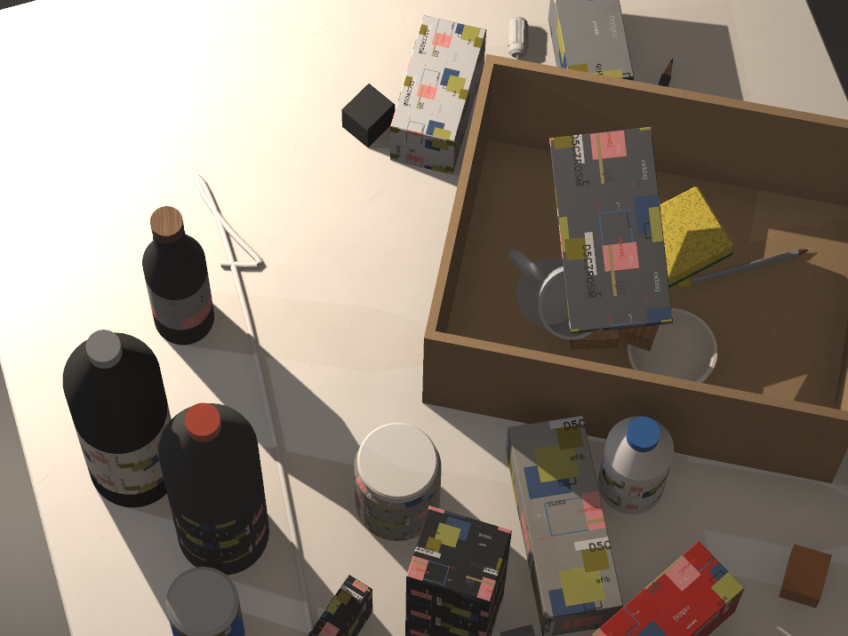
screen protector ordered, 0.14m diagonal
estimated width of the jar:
0.08m
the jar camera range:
2.49m
